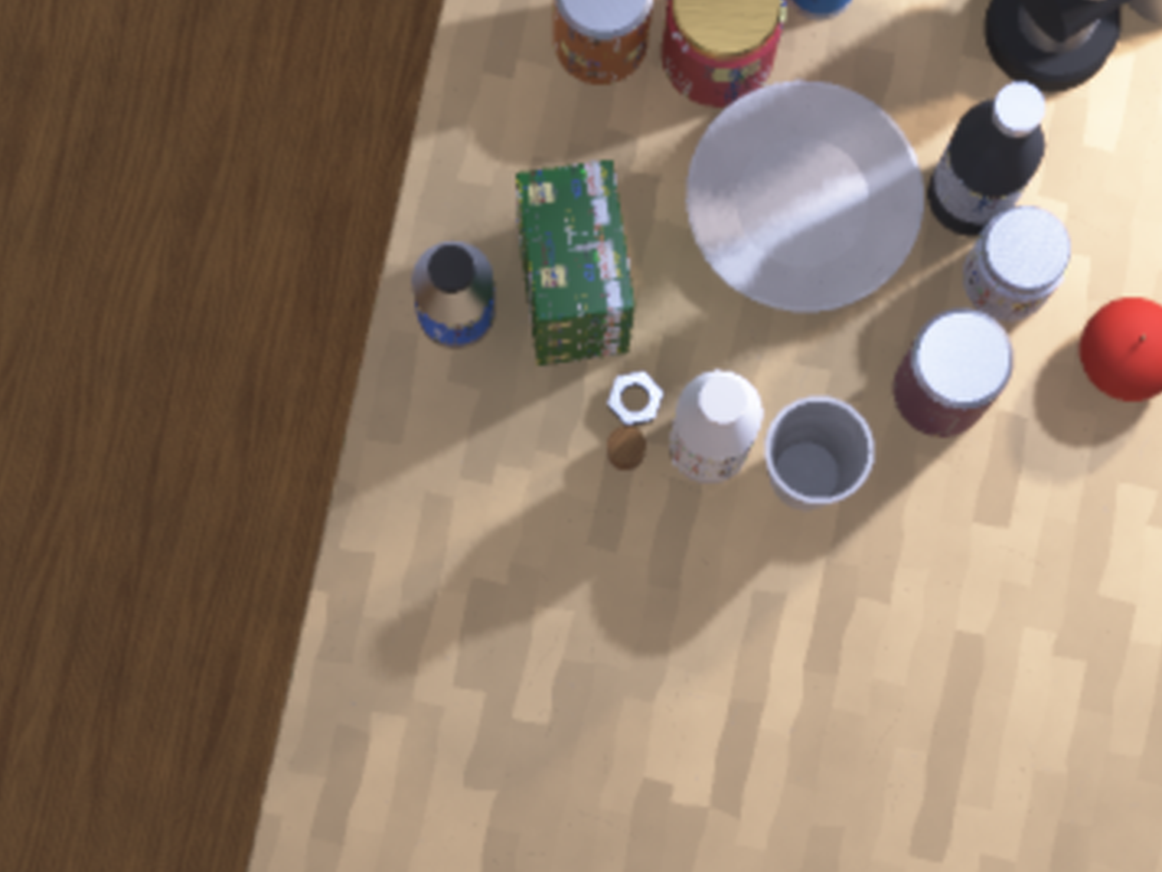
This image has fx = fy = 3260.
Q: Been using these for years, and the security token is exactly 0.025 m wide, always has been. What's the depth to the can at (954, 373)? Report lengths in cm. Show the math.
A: True span: about 6.5 cm
Edges: (911, 344), (995, 400)
Apparent span = sqrt((995 - 911)^2 + (400 - 344)^2) = 101 px
Depth = focal length * true span / apparent span = 3260 * 6.5 / 101 = 209.8 cm
